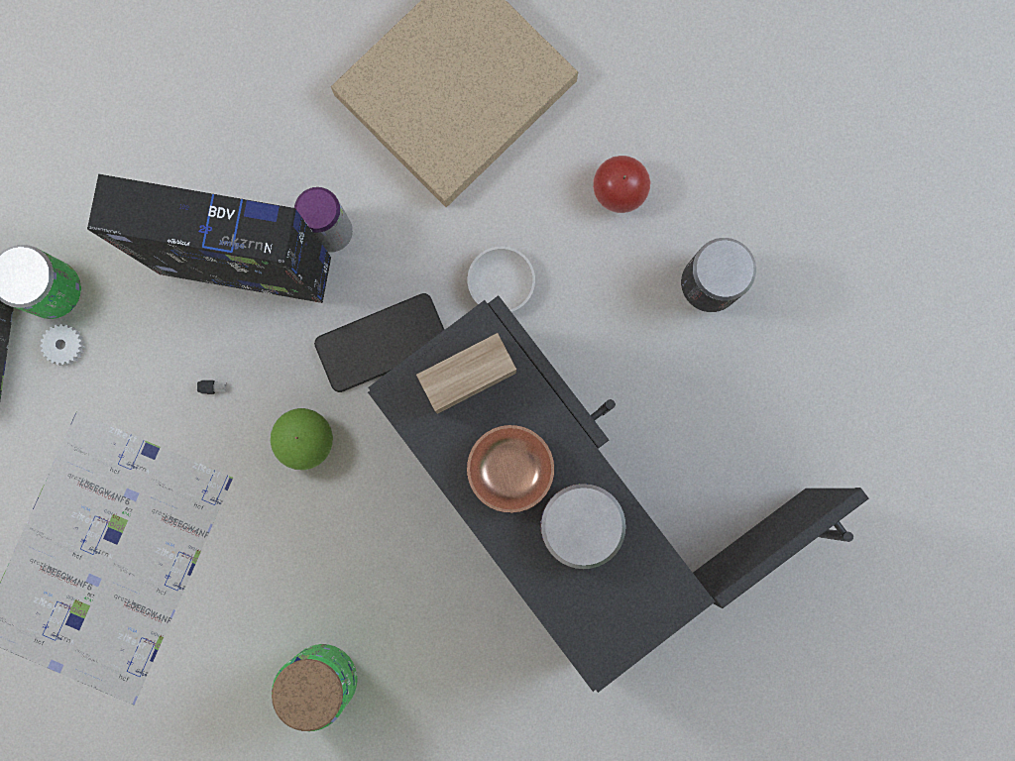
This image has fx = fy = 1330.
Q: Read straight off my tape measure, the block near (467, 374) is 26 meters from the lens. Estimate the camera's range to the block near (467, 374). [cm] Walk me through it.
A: 26 meters can't be right, so I'll go by the picture.
True size ≈ 9.0 cm
Edges: (426, 394), (506, 353)
Size in pixels = √((506 − 426)² + (394 − 353)²) = 90 px
Depth = focal length × true size / size in pixels = 1330 × 9.0 / 90 = 133.0 cm
